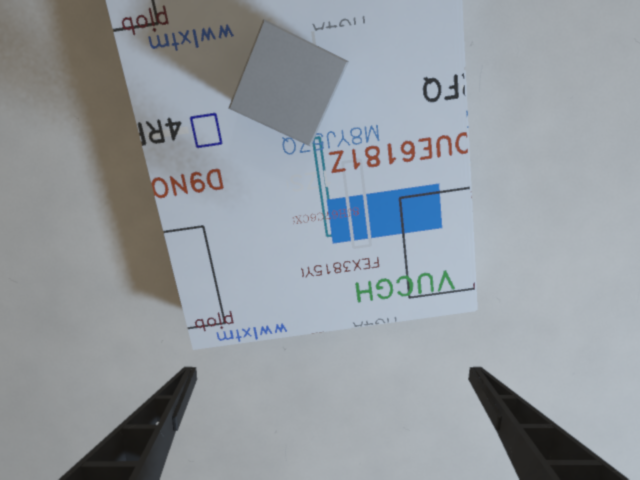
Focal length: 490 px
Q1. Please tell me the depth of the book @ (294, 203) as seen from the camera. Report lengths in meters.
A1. approximately 0.214 meters

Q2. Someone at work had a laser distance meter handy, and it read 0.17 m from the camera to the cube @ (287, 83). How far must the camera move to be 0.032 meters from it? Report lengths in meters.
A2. 0.138 meters

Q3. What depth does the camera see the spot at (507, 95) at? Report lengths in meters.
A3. approximately 0.233 meters

